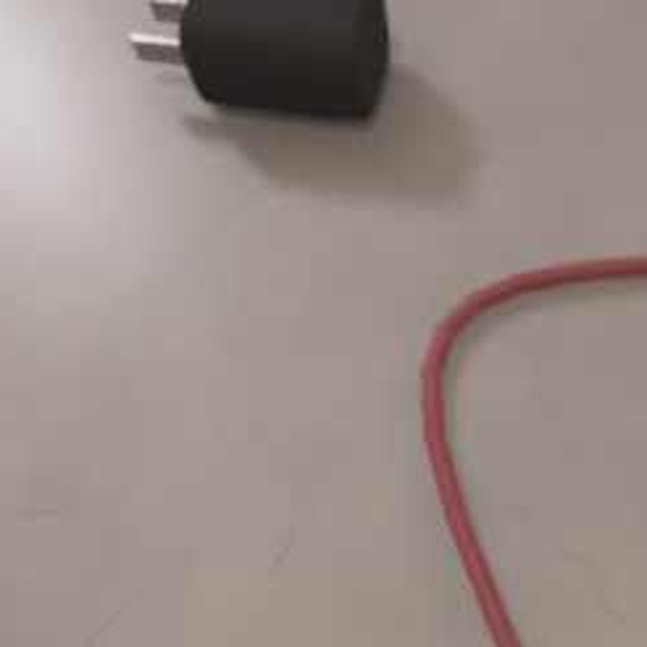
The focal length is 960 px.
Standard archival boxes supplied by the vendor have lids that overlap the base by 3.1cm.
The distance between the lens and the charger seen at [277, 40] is 22.3cm.
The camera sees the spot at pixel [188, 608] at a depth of 18.4cm.
